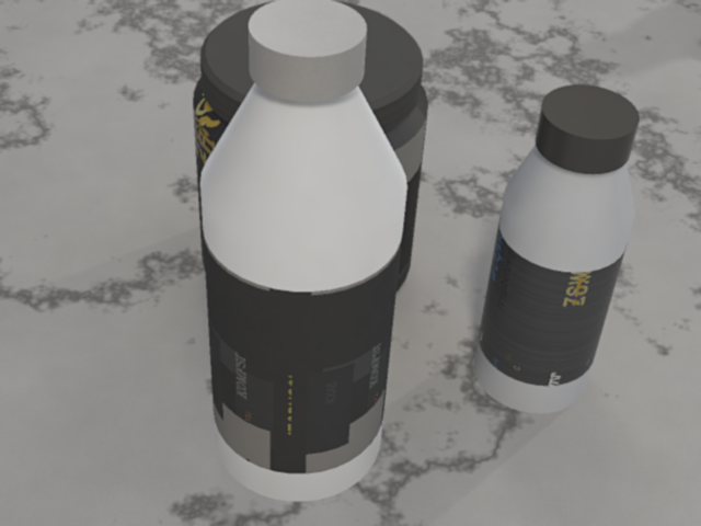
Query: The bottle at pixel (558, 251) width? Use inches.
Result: 1.6 inches
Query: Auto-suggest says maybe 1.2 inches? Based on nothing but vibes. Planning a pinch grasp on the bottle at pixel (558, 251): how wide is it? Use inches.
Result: 1.6 inches
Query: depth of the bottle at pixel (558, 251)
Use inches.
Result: 13.5 inches
